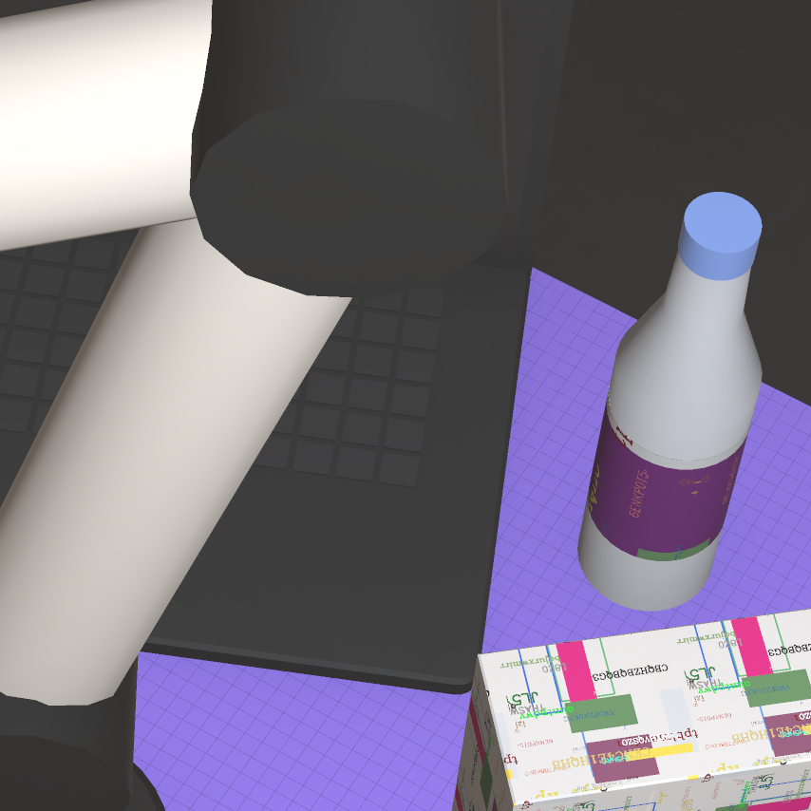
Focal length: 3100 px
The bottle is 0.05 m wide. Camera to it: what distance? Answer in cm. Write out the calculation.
Actual span = 5.0 cm (your figure)
Opposite edges: (610, 383), (751, 418)
Apparent span = √((751 − 610)² + (418 − 383)²) = 145 px
Depth = focal length × actual span ÷ apparent span = 3100 × 5.0 ÷ 145 = 106.9 cm
